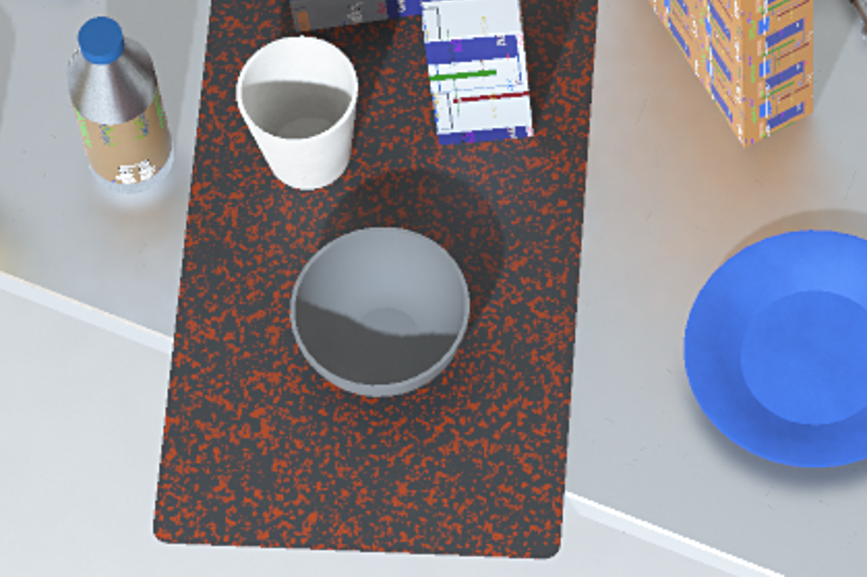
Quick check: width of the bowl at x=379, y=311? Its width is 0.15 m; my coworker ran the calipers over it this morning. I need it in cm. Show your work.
True span ≈ 15.0 cm (your figure)
No estimate is needed, so the answer is 15.0 cm.
